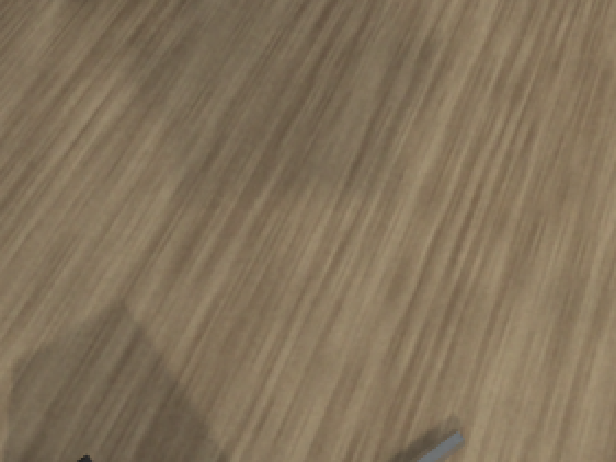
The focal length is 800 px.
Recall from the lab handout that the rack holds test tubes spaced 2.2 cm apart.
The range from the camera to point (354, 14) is 34.2 cm.
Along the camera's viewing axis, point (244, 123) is 31.2 cm out.
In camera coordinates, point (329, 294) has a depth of 28.2 cm.
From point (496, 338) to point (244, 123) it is 12.4 cm.
